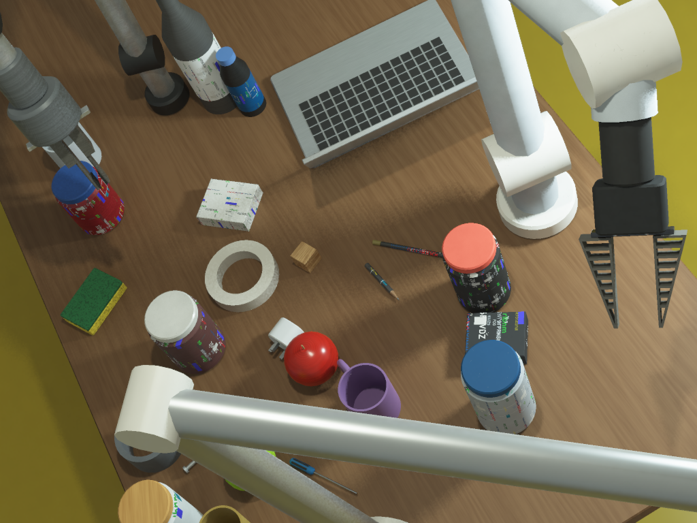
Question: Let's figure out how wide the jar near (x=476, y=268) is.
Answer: About 0.08 metres.

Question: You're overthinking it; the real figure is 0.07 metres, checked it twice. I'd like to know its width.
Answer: Based on your figure, 0.07 metres.

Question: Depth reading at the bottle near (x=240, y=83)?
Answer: The camera is 1.76 metres from the bottle near (x=240, y=83).

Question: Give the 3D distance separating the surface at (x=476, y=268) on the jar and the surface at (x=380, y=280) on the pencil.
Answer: It comes to 0.2 metres.

